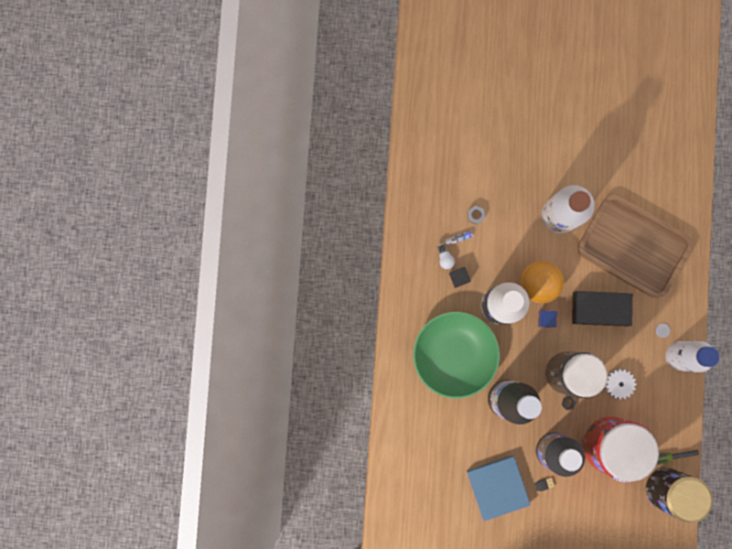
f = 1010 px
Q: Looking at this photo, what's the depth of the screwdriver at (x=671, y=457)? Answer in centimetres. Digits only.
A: 156
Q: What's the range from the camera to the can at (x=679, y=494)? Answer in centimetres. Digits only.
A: 145
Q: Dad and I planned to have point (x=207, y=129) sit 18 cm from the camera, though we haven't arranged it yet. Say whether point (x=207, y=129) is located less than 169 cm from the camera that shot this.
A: No.
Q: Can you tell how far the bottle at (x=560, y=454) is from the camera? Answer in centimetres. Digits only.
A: 146
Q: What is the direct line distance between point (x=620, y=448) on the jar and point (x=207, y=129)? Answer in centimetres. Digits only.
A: 143
